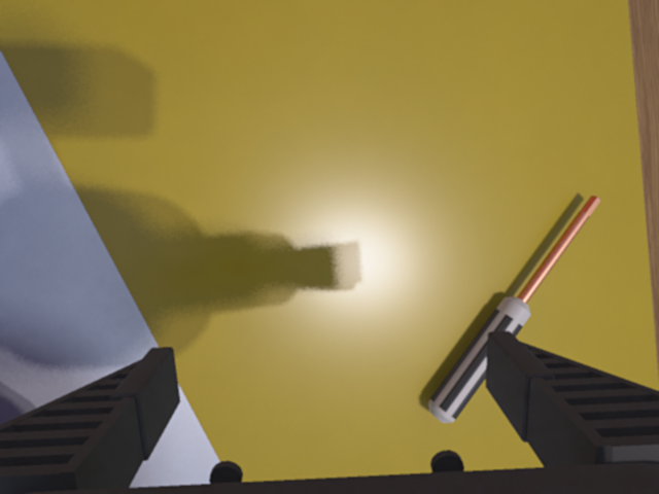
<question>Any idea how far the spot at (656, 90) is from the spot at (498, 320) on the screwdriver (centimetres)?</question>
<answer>~131.8 cm</answer>
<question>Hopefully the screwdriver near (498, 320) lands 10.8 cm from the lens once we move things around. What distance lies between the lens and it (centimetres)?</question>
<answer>Around 20.3 cm.</answer>
